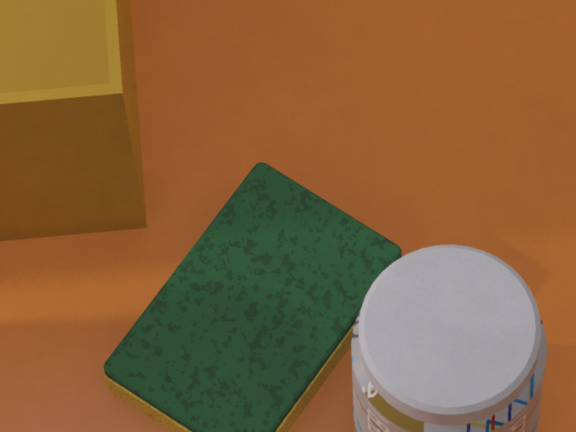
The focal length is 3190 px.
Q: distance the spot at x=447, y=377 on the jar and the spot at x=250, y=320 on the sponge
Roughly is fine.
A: 12 cm
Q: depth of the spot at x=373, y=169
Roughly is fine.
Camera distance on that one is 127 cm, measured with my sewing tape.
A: 127 cm
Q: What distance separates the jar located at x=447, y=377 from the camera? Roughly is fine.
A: 112 cm
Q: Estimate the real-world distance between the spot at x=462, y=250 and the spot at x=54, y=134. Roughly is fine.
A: 16 cm
